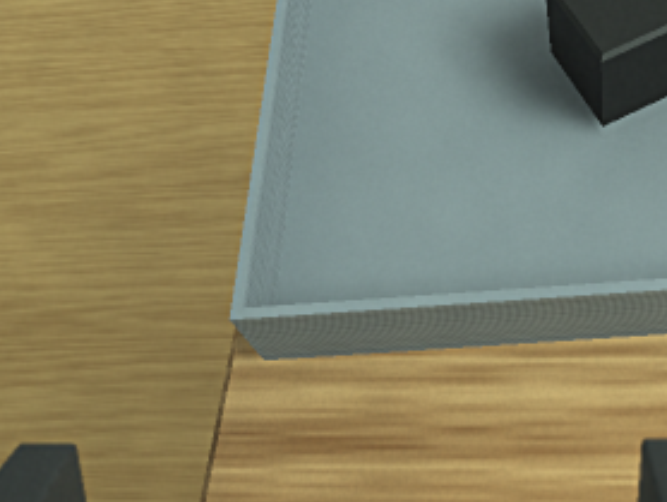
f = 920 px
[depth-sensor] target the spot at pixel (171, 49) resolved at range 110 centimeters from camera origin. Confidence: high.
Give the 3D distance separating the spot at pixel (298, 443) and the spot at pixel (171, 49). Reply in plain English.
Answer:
The 3D distance between the spot at pixel (298, 443) and the spot at pixel (171, 49) comes to 99.9 centimeters.
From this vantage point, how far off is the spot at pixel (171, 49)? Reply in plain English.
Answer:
The spot at pixel (171, 49) is at a depth of 110 centimeters.
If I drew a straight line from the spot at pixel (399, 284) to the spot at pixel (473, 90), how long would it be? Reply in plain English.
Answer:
The segment joining the spot at pixel (399, 284) and the spot at pixel (473, 90) has a length of 4.3 centimeters.
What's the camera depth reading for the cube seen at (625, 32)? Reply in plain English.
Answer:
The range from the camera to the cube seen at (625, 32) is 14.7 centimeters.
